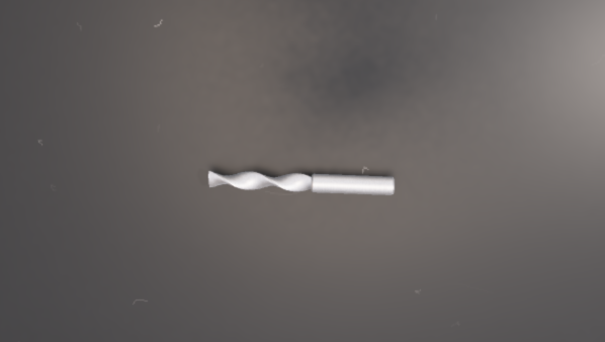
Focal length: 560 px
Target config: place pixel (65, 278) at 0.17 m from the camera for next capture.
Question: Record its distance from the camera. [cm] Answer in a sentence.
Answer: It's about 36.5 cm away.

